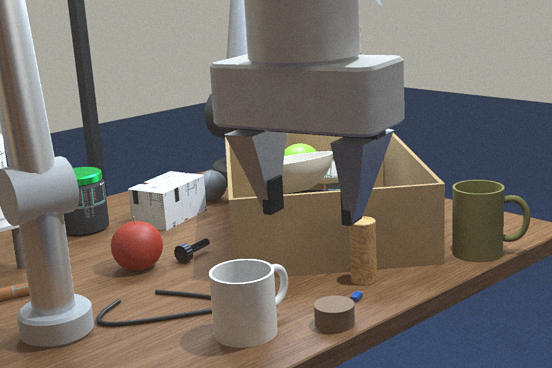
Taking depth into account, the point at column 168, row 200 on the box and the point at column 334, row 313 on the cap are 19.2 inches apart.
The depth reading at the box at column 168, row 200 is 53.3 inches.
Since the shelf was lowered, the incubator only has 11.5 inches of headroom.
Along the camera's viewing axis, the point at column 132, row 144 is 206.7 inches out.
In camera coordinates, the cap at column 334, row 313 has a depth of 37.7 inches.
